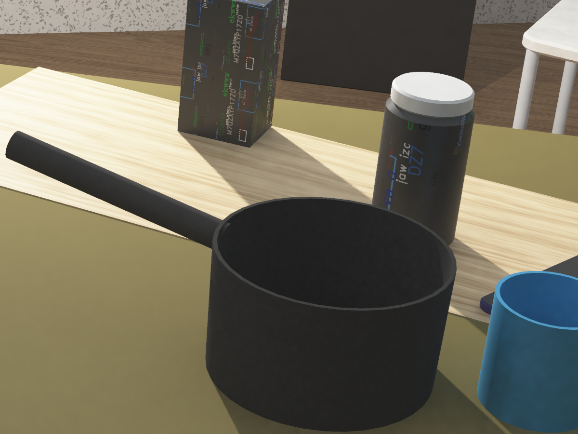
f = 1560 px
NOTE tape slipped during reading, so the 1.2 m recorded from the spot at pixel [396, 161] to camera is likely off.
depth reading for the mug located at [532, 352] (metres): 1.049
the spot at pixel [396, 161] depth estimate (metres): 1.265
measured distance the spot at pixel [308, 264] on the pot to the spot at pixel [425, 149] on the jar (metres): 0.151
